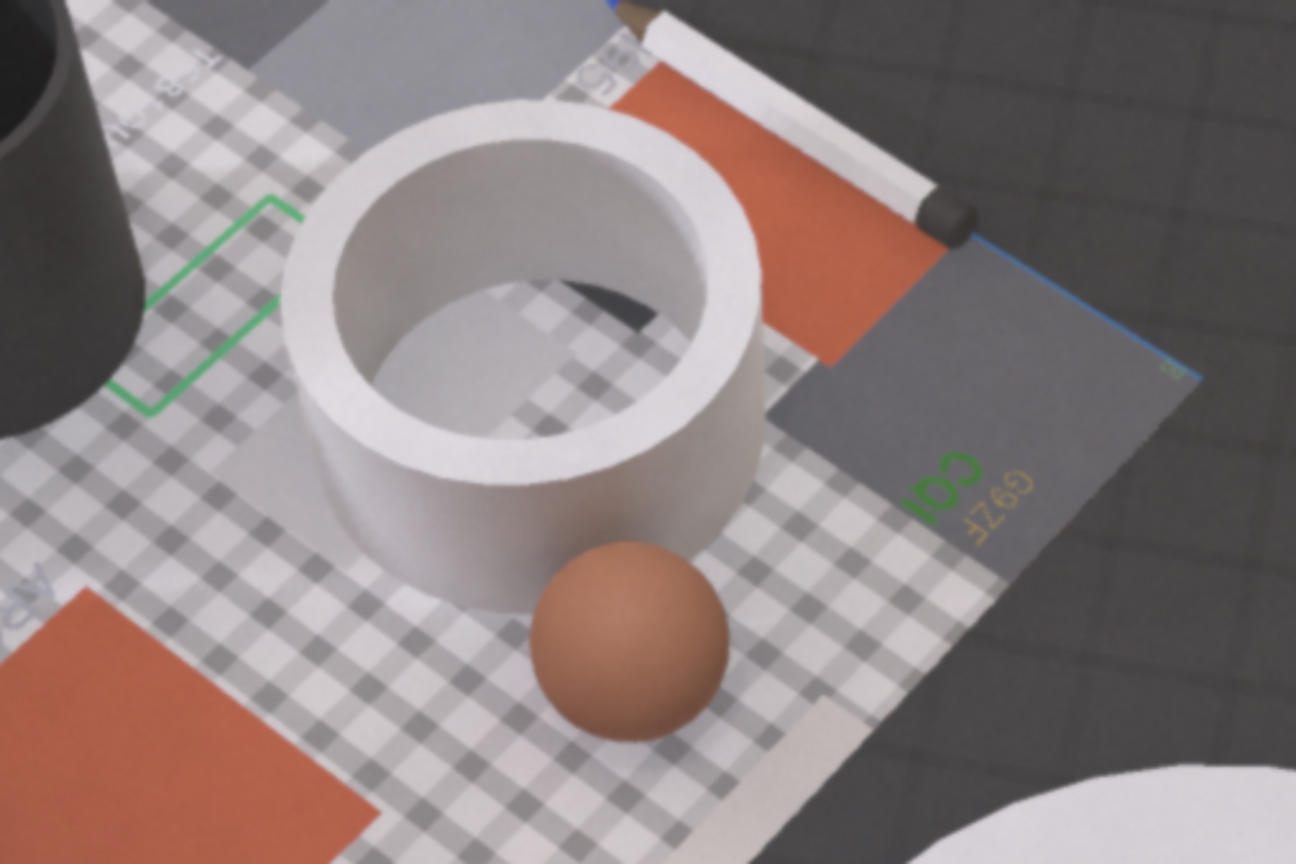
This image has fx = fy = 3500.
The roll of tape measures 9.4 cm across.
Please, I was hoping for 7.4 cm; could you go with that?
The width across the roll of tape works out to 9.4 cm.
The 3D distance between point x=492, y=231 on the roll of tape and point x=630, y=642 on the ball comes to 12.1 cm.
